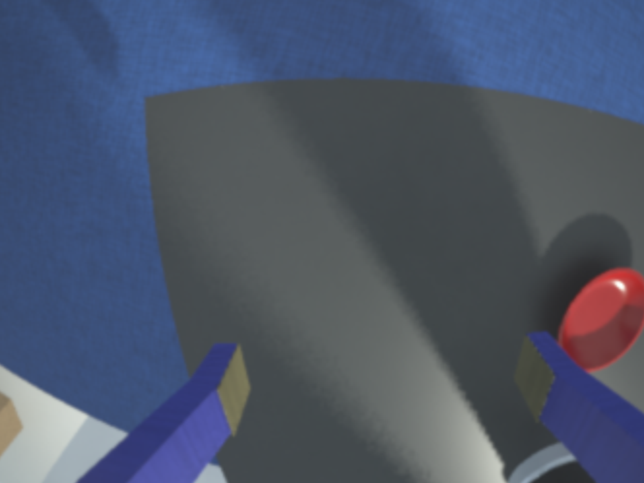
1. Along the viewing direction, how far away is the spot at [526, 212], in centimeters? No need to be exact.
Approx. 18 centimetres.
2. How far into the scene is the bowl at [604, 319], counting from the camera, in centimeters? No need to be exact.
Approx. 19 centimetres.
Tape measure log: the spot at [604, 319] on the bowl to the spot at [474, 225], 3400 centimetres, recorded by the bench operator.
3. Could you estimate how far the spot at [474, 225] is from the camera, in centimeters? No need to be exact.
Approx. 19 centimetres.
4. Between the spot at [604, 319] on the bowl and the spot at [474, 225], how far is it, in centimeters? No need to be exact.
3400 centimetres can't be right. It looks like about 13 centimetres.
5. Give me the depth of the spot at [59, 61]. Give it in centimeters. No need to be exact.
Approx. 17 centimetres.
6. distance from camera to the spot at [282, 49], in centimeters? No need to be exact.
Approx. 17 centimetres.
